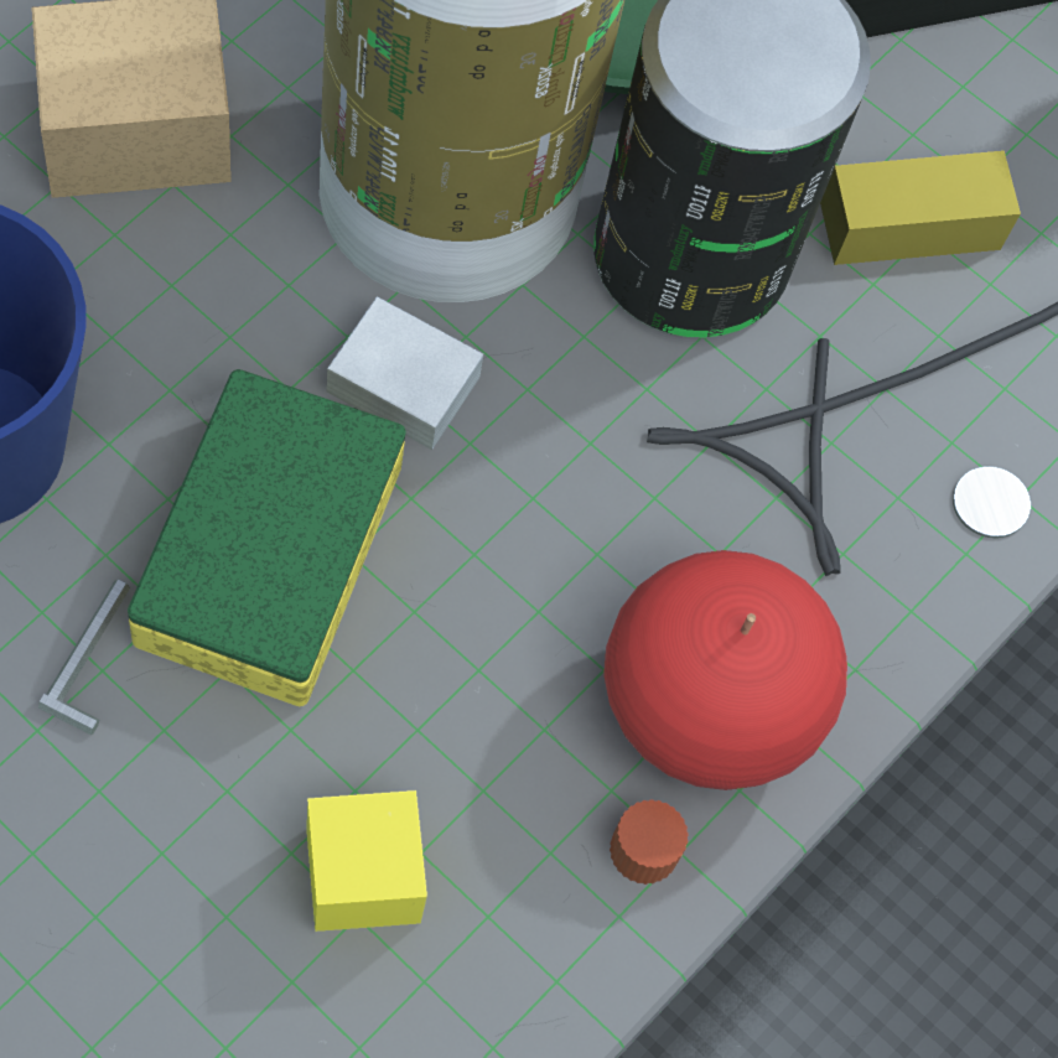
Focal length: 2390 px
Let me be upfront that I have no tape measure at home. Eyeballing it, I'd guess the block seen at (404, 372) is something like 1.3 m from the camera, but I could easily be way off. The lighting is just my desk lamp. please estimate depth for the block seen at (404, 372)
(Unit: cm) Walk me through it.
Physical span ≈ 4.2 cm
Edge pixels: (347, 340), (461, 403)
Span in pixels = √((461 − 347)² + (403 − 340)²) = 130 px
Depth = focal length × physical span ÷ span in pixels = 2390 × 4.2 ÷ 130 = 77.2 cm
